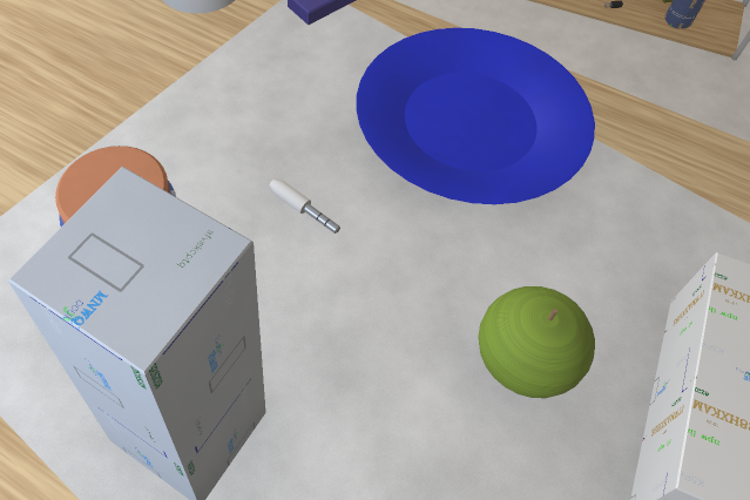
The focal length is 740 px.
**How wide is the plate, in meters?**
Approximately 0.18 meters.

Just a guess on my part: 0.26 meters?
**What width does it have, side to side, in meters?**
Approximately 0.18 meters.

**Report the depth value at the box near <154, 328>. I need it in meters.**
Approximately 0.267 meters.

